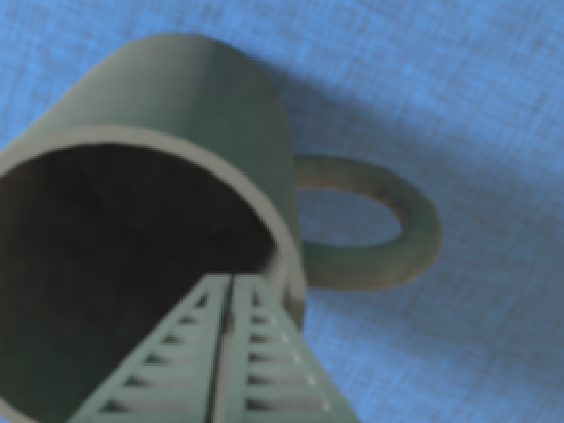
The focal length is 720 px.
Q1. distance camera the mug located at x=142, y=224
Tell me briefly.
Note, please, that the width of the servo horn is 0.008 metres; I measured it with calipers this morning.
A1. Roughly 0.246 metres from the viewpoint.

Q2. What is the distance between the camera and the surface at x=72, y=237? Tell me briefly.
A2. Looks like 0.212 metres.

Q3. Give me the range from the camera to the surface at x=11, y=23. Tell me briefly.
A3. 0.222 metres from the camera.

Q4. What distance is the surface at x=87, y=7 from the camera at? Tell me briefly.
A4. Looks like 0.221 metres.

